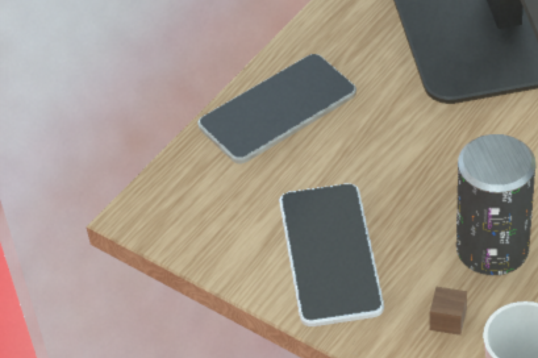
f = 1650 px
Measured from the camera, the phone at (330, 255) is 1.47 m away.
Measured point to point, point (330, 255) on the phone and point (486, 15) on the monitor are 0.34 m apart.
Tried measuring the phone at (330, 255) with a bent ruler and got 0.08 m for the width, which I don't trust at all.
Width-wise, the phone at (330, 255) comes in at 0.07 m.
